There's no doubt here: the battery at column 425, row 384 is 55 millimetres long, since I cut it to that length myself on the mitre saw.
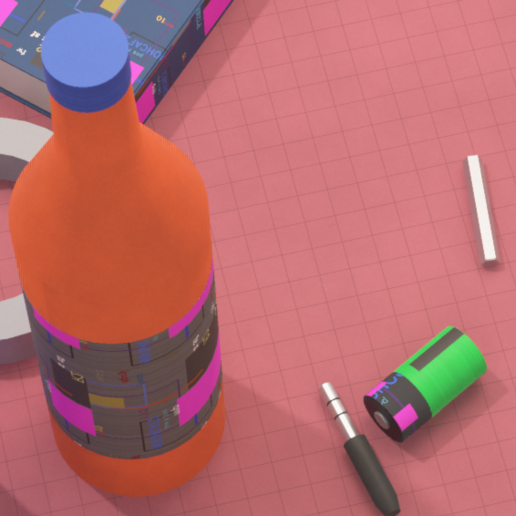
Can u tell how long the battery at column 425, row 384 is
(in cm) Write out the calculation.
Actual span = 5.5 cm (from the question)
No estimate is needed, so the answer is 5.5 cm.
